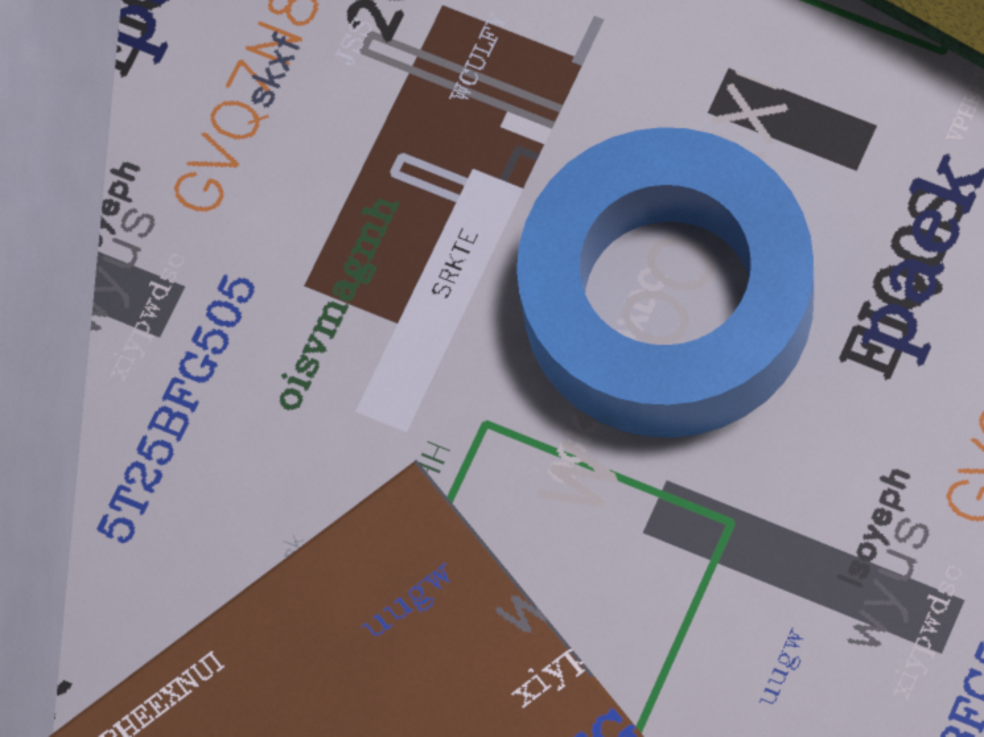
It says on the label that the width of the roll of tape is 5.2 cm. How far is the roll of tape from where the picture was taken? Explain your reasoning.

True size: about 5.2 cm (given)
Endpoints: (518, 281), (812, 281)
Apparent size = 812 - 518 = 294 px
Focal length: about 4710 px
Depth = focal length * true size / apparent size = 4710 * 5.2 / 294 = 83.3 cm
